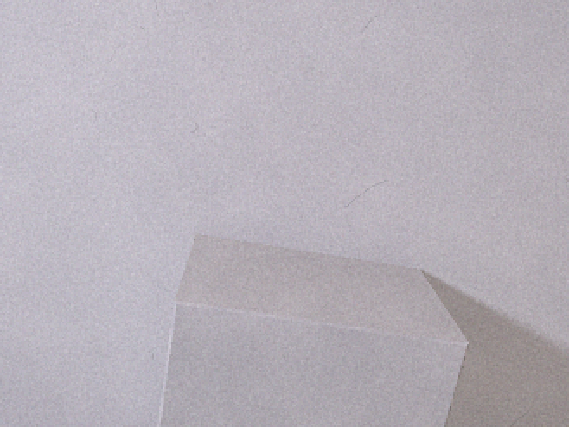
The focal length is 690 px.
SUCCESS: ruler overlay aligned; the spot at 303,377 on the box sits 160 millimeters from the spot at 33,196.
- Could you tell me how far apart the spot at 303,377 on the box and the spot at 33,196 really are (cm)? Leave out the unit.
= 16
